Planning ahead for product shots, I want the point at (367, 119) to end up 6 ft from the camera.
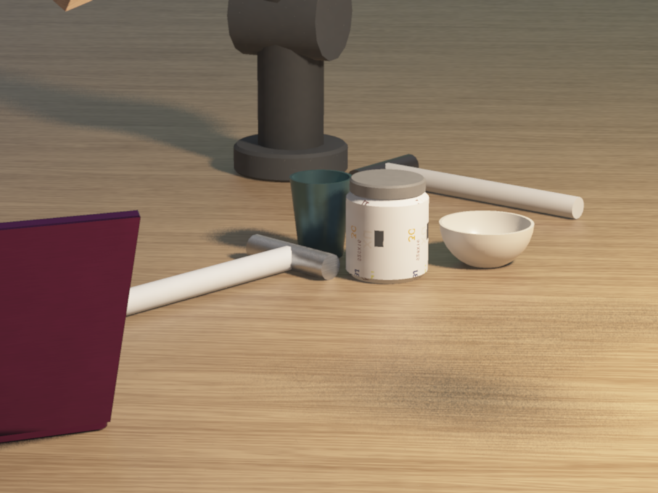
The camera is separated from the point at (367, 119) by 9 ft.
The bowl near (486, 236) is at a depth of 6 ft.
